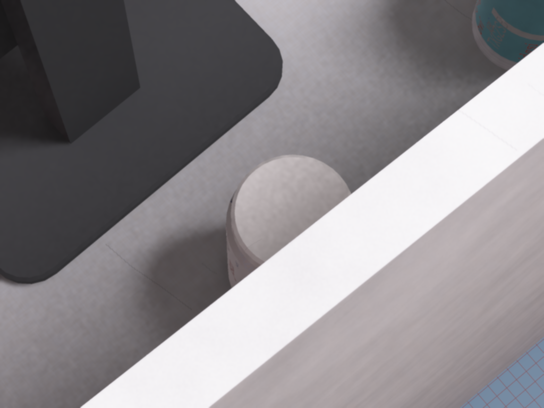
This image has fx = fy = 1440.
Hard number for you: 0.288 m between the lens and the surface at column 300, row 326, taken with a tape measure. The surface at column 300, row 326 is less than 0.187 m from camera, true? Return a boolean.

false

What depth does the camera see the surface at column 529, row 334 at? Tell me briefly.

Depth: 1.113 m.

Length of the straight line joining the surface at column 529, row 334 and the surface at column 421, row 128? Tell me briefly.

Straight line: 0.453 m.

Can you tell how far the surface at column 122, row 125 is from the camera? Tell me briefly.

The camera is 0.69 m from the surface at column 122, row 125.

